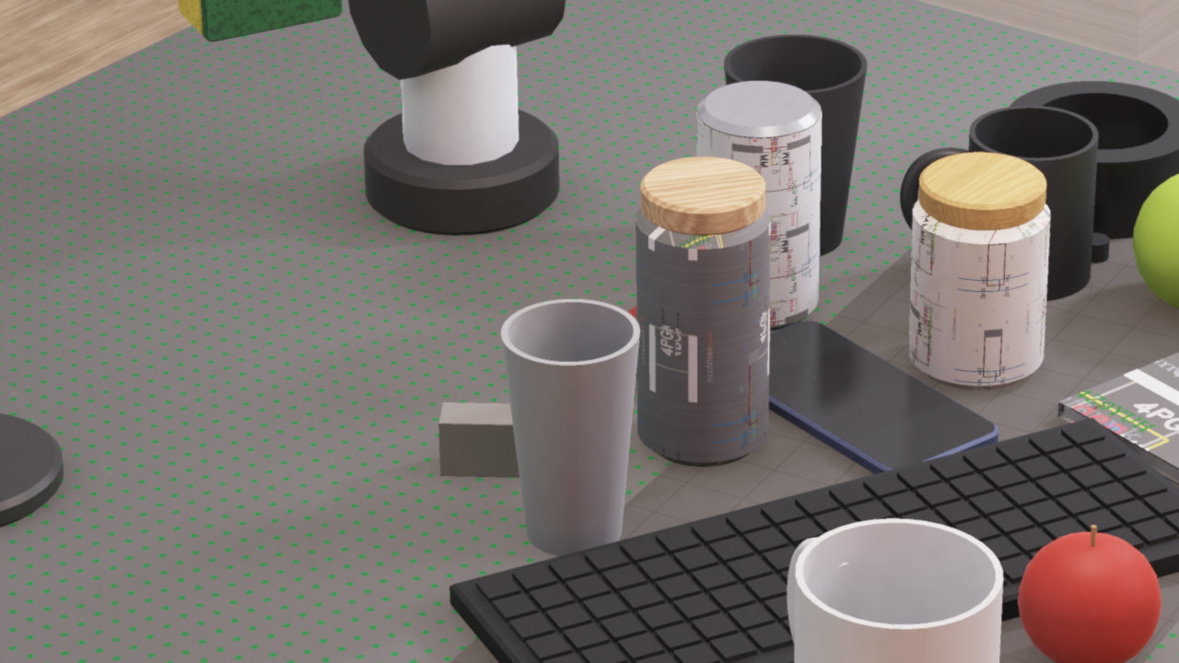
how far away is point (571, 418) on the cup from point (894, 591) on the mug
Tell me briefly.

0.2 m or so.

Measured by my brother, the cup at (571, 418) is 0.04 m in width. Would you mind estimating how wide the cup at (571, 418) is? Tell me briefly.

0.04 m wide.

